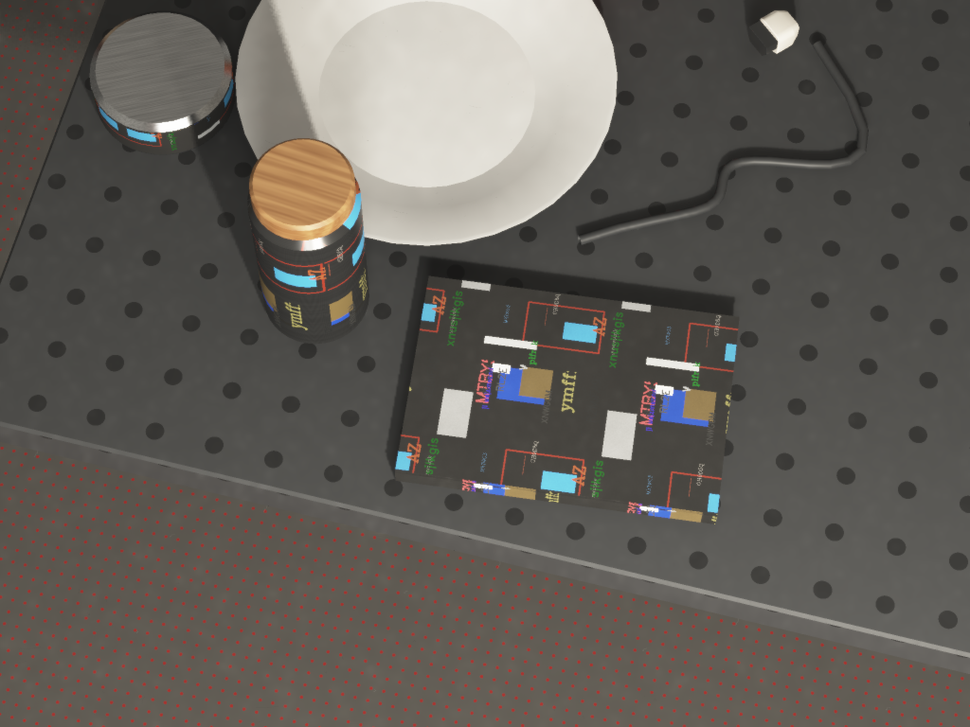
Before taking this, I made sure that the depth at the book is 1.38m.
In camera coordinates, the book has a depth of 1.38m.
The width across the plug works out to 0.03m.
